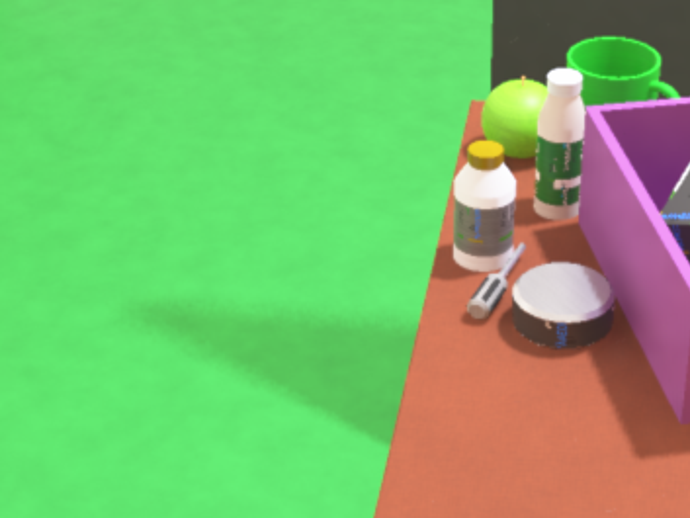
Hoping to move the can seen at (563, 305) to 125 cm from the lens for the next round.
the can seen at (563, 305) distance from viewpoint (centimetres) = 137
